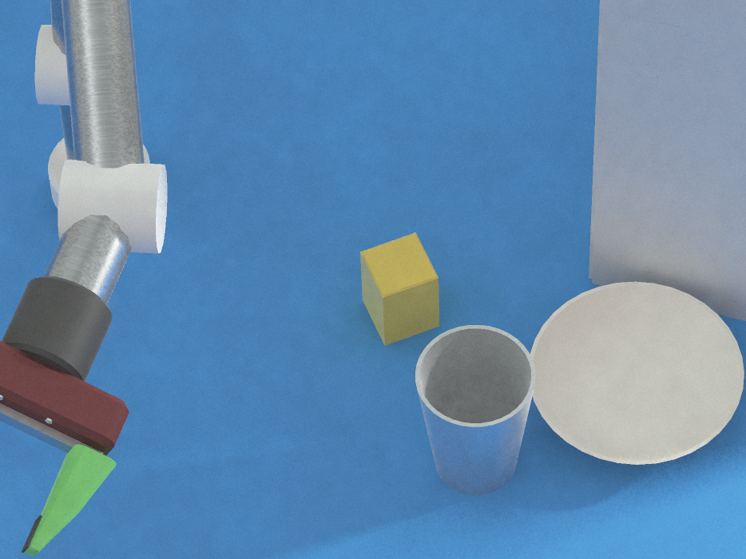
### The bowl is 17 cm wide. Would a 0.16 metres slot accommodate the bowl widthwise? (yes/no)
No.

